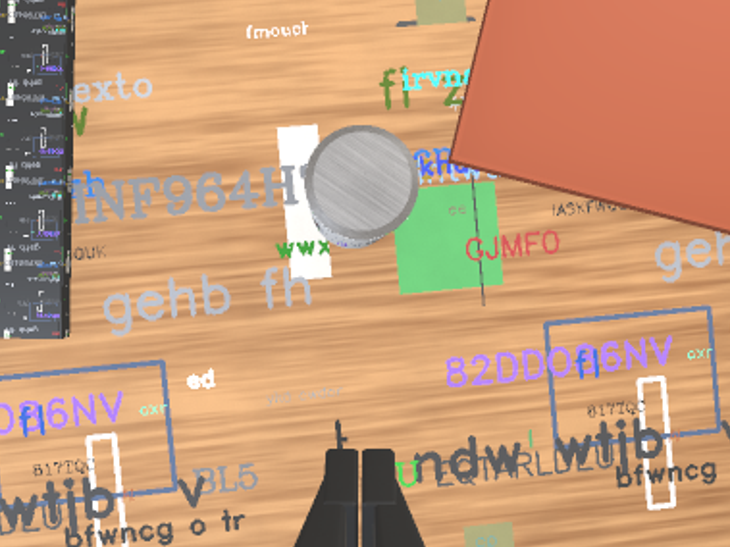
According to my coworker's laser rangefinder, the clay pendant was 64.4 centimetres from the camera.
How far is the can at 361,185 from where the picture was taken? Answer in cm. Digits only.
31.6
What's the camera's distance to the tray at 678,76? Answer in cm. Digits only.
45.8
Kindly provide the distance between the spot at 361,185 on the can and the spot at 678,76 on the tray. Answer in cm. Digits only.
26.7
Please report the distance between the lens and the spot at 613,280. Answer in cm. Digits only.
45.9
